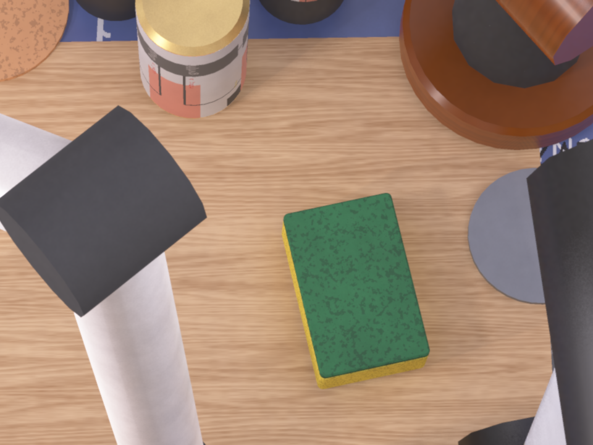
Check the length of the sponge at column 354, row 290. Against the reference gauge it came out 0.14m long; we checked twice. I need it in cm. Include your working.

Real size = 14.0 cm (given)
Answer: 14.0 cm
